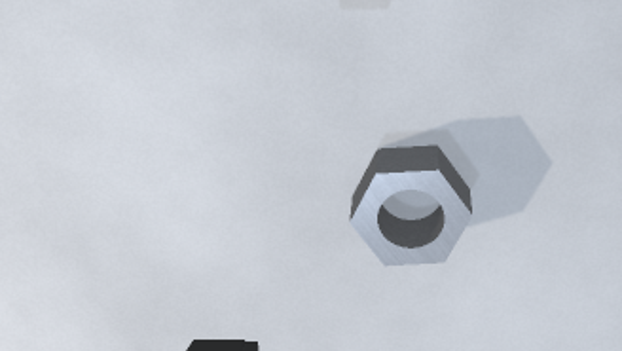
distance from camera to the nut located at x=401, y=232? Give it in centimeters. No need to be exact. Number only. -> 26
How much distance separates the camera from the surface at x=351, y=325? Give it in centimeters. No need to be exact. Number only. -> 28
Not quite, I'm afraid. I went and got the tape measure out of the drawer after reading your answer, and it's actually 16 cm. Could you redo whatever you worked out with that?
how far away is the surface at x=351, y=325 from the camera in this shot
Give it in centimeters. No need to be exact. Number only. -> 16
